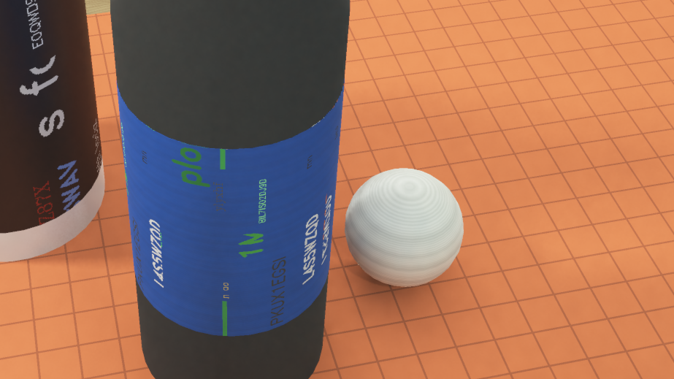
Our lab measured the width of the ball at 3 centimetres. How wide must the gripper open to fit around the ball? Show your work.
Actual size = 3.0 cm (as stated)
No estimate is needed, so the answer is 3.0 cm.
